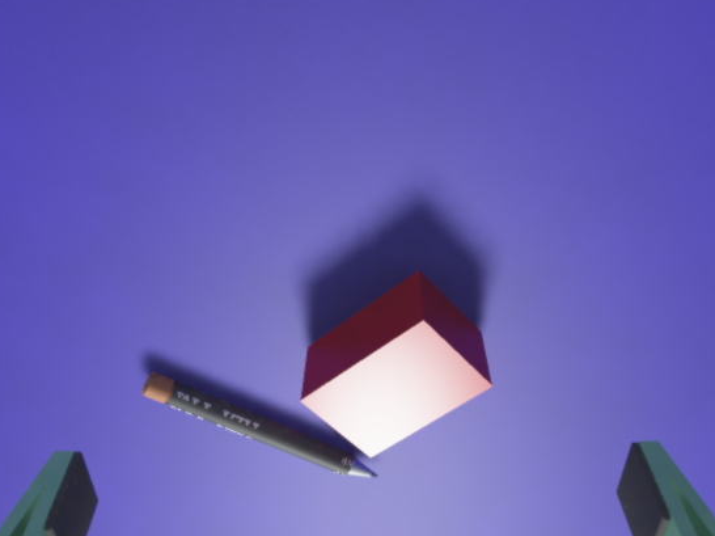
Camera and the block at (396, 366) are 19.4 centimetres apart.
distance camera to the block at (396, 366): 19.4 centimetres
